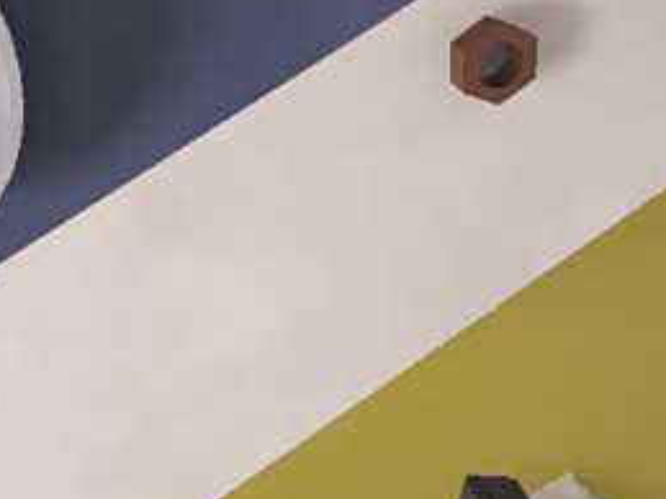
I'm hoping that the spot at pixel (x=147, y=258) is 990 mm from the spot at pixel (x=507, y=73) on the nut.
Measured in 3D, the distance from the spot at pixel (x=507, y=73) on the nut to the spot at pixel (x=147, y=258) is 116 mm.
